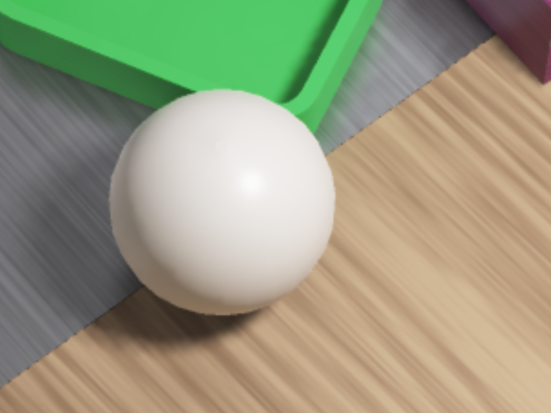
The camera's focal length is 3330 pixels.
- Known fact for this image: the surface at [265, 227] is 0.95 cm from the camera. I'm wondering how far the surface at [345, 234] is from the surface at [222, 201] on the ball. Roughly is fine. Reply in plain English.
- Approximately 0.08 metres.
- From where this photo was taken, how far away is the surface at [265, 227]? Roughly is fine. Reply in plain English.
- It looks closer to 0.95 metres, so I'd double-check that 0.95 cm.
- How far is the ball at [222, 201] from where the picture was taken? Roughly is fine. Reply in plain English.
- 0.95 metres.
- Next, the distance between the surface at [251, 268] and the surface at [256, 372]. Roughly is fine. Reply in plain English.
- They're about 0.05 metres apart.
